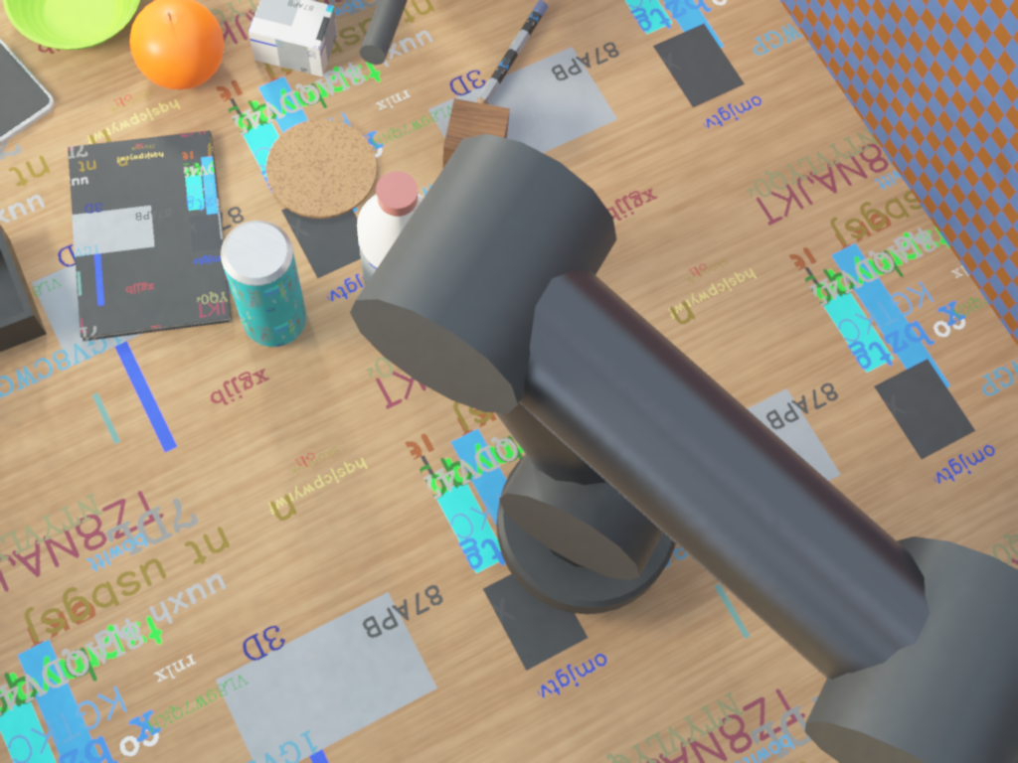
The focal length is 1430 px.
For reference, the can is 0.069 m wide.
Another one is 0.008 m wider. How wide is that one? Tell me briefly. Going by the figure you gave, it's 0.077 m.
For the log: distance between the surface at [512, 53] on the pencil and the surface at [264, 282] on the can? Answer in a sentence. Between the surface at [512, 53] on the pencil and the surface at [264, 282] on the can, the distance is 0.479 m.
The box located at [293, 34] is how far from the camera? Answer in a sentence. Relative to the camera, the box located at [293, 34] sits at a depth of 1.637 m.
